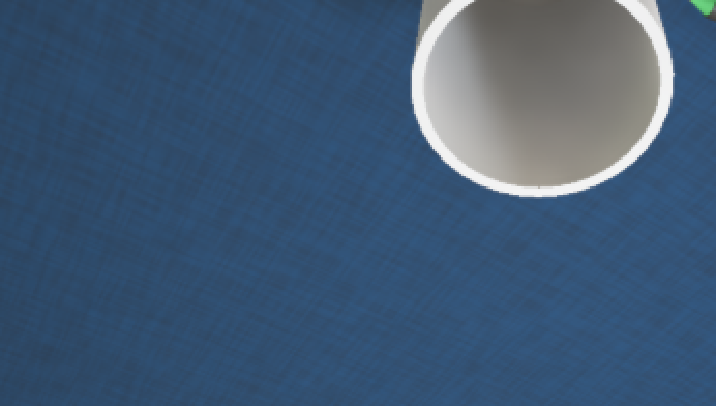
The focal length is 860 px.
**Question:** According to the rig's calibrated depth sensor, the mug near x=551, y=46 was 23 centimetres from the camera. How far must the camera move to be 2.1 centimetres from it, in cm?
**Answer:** Going by the figure you gave, it's 20.9 centimetres.

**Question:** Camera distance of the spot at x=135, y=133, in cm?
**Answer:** The depth is 30.4 centimetres.

